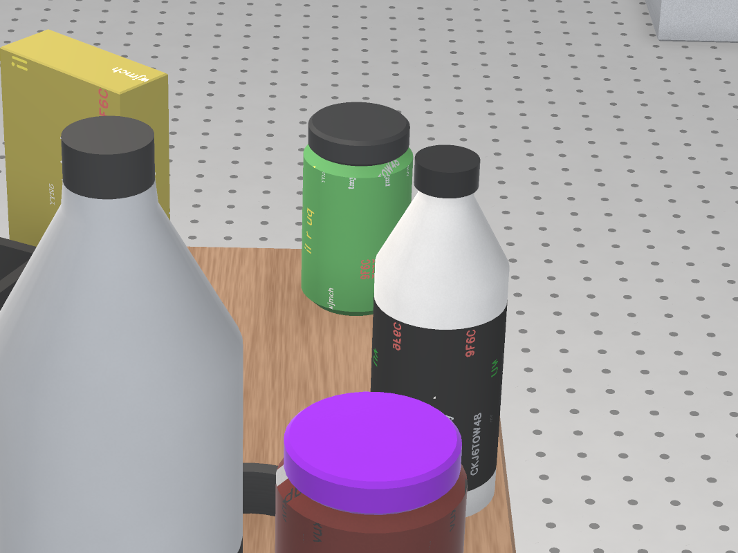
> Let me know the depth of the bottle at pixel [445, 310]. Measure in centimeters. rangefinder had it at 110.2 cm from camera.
That's 110.2 cm.
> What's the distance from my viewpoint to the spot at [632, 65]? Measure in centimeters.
387.1 cm from the camera.
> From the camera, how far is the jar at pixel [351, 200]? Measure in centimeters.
Depth: 130.5 cm.
